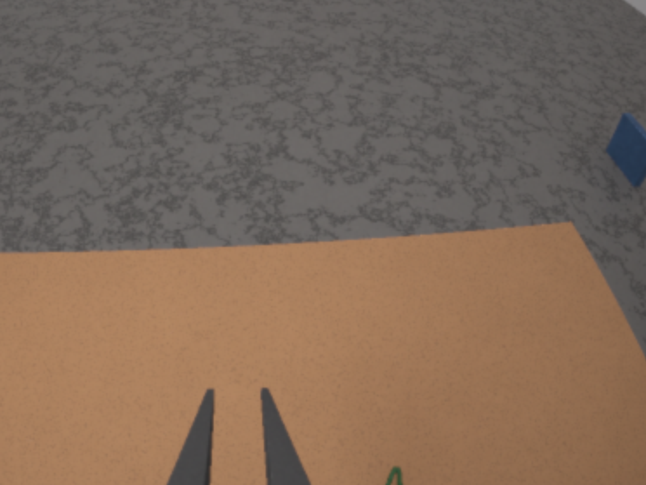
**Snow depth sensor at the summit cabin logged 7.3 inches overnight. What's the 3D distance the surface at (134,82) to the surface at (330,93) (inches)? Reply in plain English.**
The Euclidean distance from the surface at (134,82) to the surface at (330,93) measures 41 inches.

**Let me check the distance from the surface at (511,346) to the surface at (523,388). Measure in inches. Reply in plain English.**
Straight-line distance, the surface at (511,346) to the surface at (523,388): 2 inches.

